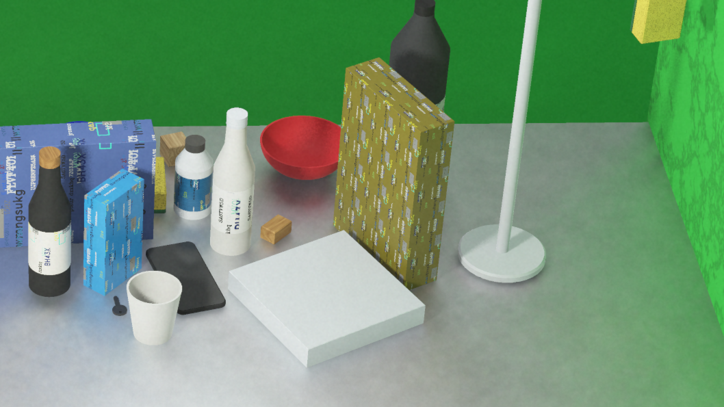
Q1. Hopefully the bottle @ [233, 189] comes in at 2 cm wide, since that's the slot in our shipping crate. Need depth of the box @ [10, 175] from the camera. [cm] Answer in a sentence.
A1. It's 385 cm away.

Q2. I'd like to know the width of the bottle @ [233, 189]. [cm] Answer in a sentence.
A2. My estimate is 6 cm.

